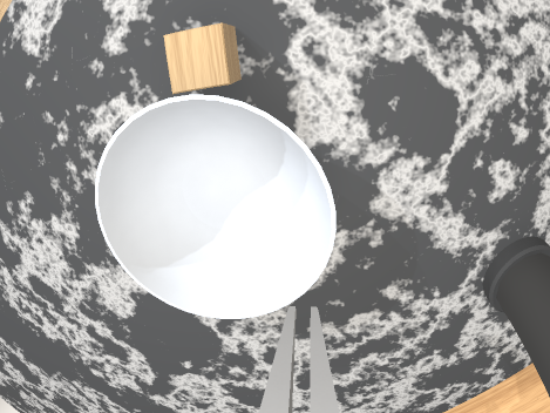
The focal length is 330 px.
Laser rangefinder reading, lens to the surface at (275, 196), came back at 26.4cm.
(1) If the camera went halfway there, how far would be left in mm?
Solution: 132
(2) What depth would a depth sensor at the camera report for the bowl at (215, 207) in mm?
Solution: 275
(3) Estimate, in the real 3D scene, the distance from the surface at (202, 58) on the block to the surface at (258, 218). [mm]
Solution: 137
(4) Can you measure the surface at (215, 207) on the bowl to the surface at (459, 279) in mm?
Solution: 245
